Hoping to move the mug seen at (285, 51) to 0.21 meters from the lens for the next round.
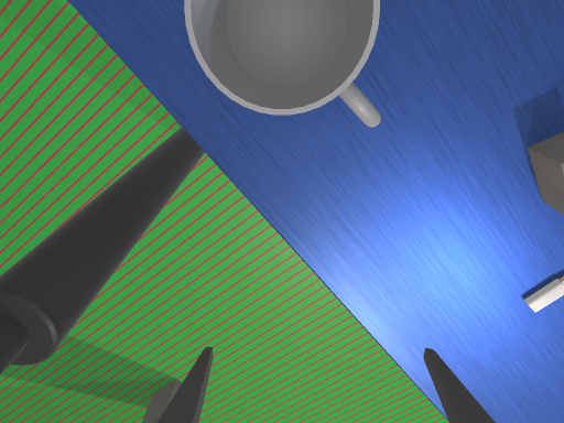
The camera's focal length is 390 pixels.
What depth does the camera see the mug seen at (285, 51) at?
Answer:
~0.277 meters
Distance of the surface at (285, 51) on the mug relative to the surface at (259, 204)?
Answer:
~0.123 meters
